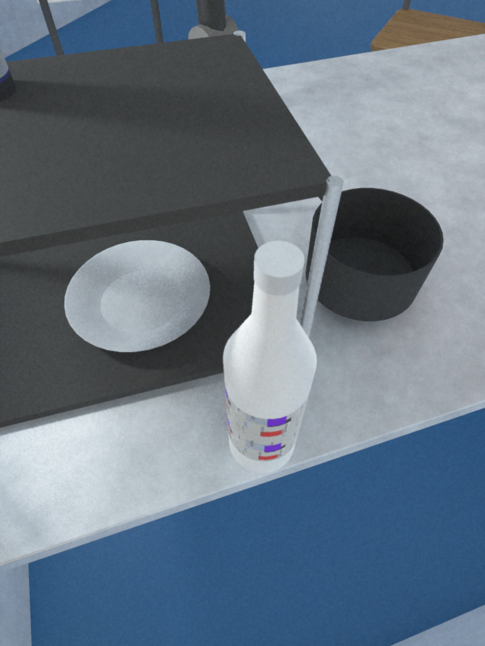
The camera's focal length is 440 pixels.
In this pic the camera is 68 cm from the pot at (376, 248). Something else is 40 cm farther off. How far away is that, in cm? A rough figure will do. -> 108 cm
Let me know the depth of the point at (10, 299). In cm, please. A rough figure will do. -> 61 cm
